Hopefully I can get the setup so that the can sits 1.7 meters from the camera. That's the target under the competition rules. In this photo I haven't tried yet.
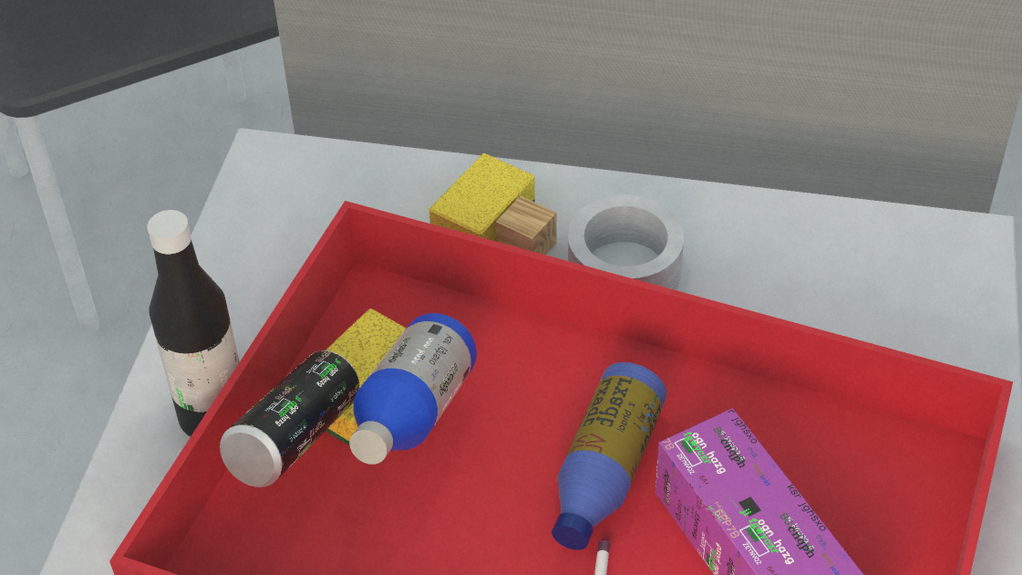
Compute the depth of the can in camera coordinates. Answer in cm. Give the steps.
Actual size ~ 5.2 cm
Edges: (266, 394), (314, 442)
Size in pixels = sqrt((314 - 266)**2 + (442 - 394)**2) = 68 px
Focal length ~ 1640 px
Depth = focal length * actual size / size in pixels = 1640 * 5.2 / 68 = 125.4 cm
